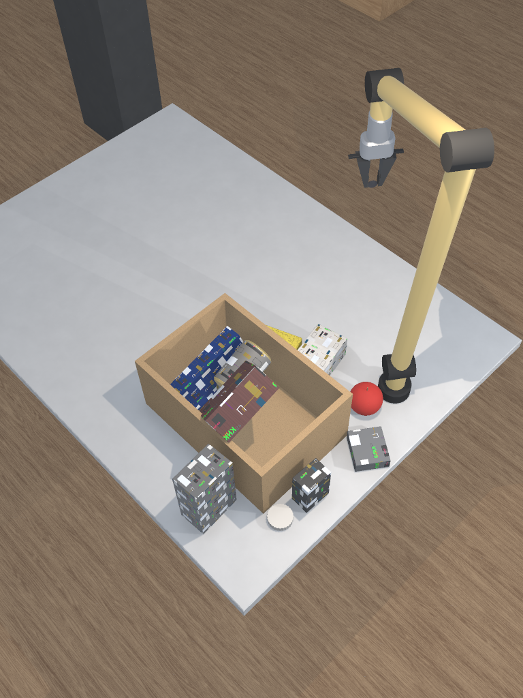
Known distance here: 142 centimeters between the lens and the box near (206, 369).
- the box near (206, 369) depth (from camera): 142 centimeters
